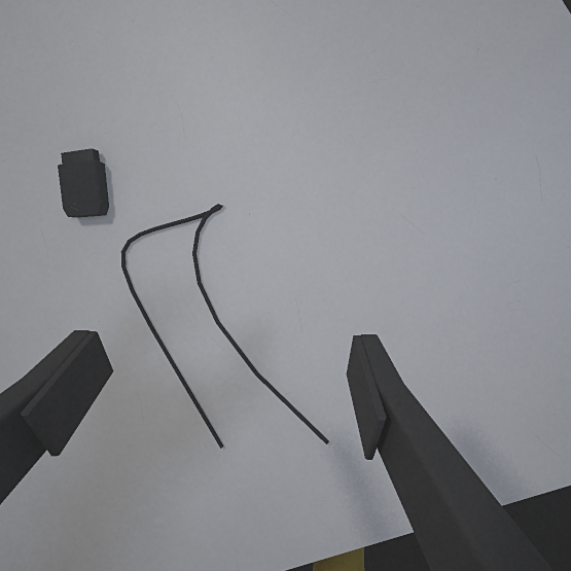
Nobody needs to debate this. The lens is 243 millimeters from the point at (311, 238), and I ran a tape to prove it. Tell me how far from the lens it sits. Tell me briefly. The answer is 243 millimeters.
